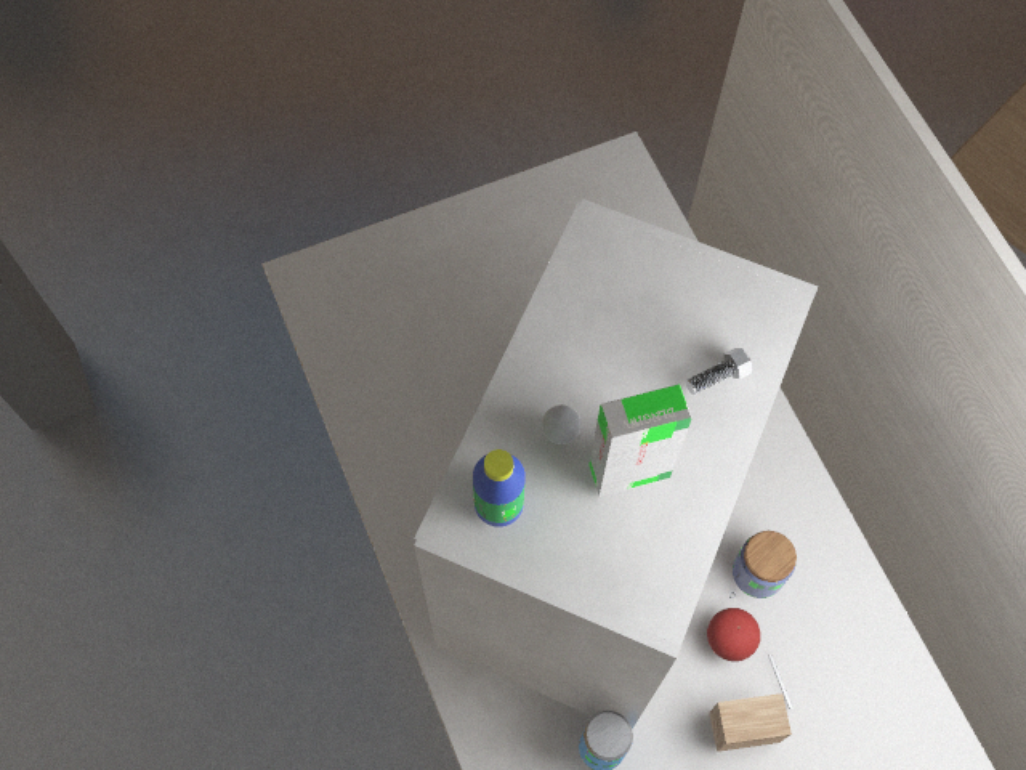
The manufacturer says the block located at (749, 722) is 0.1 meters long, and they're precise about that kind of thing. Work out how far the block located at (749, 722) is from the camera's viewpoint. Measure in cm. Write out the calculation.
True span = 10.0 cm, as given
Edge pixels: (713, 727), (787, 717)
Span in pixels = sqrt((787 - 713)^2 + (727 - 717)^2) = 75 px
Focal length: about 1240 px
Distance from the camera = focal length * true span / span in pixels = 1240 * 10.0 / 75 = 165.3 cm
